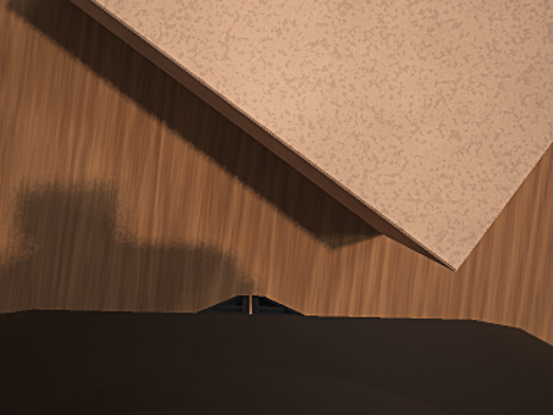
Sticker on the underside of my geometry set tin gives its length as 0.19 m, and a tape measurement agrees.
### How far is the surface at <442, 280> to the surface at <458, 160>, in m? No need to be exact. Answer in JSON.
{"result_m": 0.1}

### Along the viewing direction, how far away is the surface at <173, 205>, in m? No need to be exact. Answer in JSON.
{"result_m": 0.2}

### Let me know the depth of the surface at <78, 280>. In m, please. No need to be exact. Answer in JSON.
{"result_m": 0.2}

